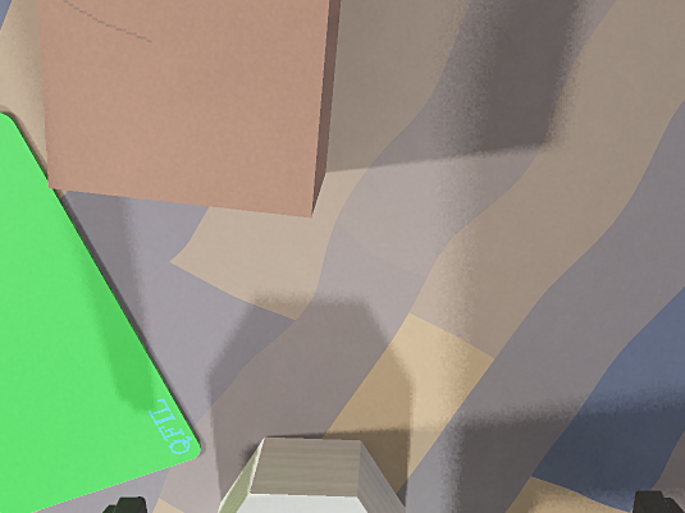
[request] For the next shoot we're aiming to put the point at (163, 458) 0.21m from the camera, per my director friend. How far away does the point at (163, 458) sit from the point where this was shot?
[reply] In camera coordinates, the point at (163, 458) has a depth of 0.181m.
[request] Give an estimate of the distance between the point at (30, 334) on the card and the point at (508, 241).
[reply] The Euclidean distance from the point at (30, 334) on the card to the point at (508, 241) measures 0.105m.
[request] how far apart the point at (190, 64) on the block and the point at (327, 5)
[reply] The segment joining the point at (190, 64) on the block and the point at (327, 5) has a length of 0.023m.
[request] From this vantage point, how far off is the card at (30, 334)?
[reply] The card at (30, 334) has a depth from the camera of 0.171m.
